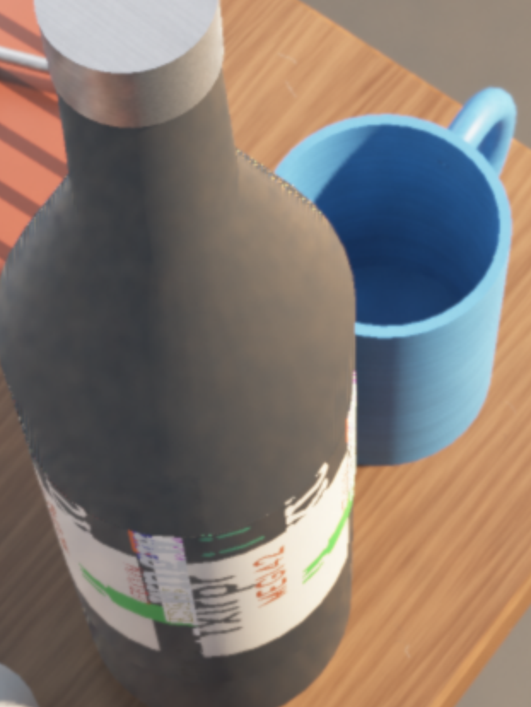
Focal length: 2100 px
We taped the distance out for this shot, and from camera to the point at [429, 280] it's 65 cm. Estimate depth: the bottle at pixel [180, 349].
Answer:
The depth is 41 cm.
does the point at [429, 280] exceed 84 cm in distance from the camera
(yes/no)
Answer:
no
